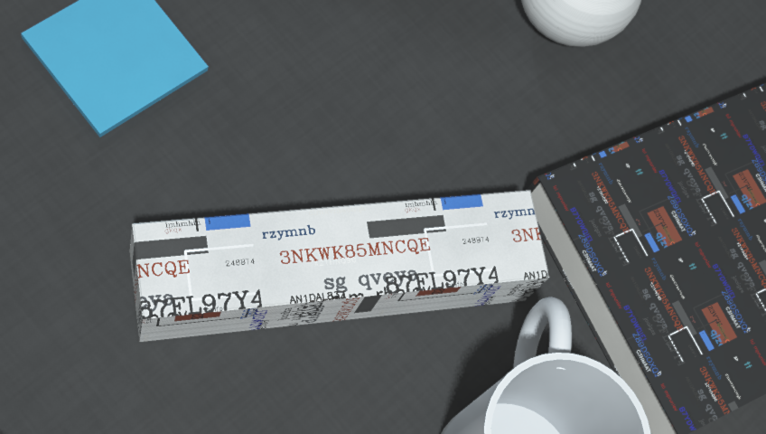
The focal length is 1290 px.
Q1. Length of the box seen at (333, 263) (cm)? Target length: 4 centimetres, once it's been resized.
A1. I'd put the box seen at (333, 263) at 20 centimetres.

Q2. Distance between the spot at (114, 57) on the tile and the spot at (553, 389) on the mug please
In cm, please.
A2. About 28 centimetres.

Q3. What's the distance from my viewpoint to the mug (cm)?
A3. Depth: 60 centimetres.

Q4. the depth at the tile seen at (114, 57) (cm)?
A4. 66 centimetres from the camera.

